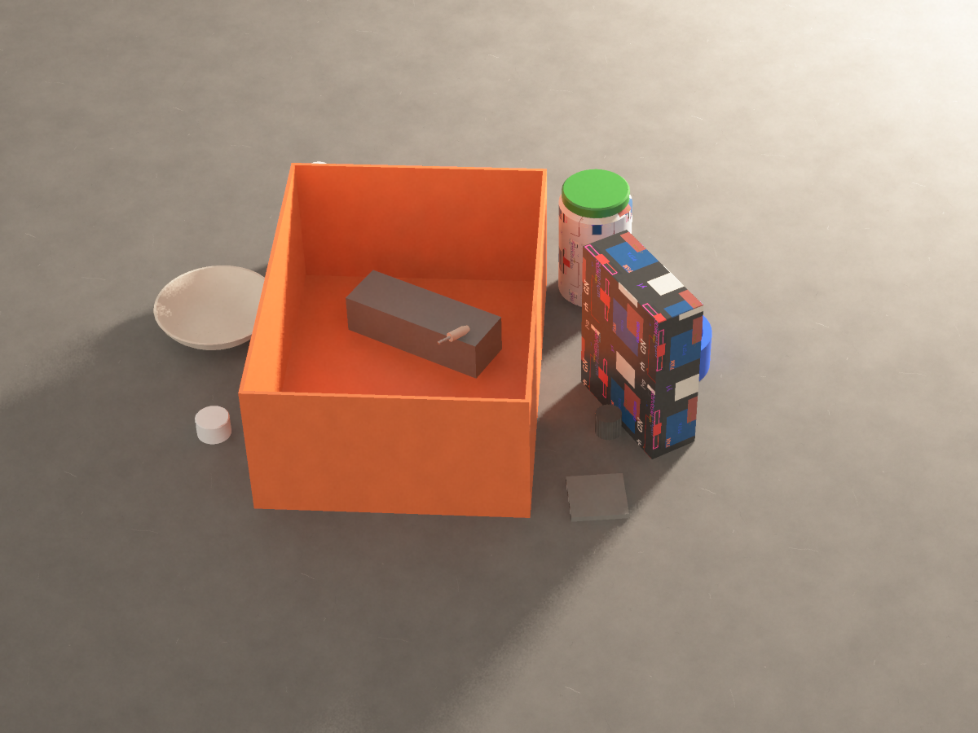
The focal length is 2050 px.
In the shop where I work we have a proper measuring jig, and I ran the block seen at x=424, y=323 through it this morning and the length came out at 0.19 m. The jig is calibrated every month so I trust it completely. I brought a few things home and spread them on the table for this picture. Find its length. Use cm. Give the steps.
Physical size ≈ 19.0 cm (from the question)
There's nothing to calculate: the length is 19.0 cm.
